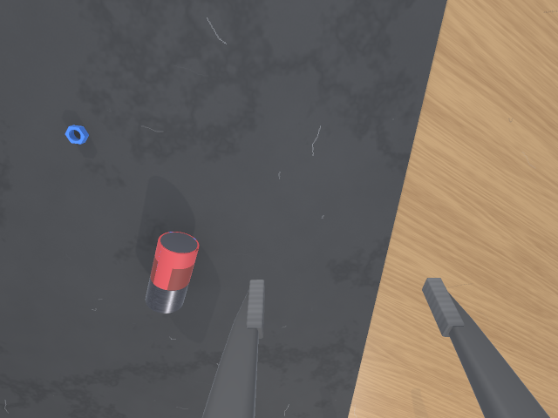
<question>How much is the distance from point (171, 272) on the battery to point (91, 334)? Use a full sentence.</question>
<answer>The direct distance between point (171, 272) on the battery and point (91, 334) works out to 116 millimeters.</answer>
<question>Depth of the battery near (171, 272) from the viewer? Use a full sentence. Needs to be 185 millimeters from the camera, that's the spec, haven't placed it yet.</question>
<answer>Along the camera's viewing axis, the battery near (171, 272) is 196 millimeters out.</answer>
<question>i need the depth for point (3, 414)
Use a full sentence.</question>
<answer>Point (3, 414) is at a depth of 286 millimeters.</answer>
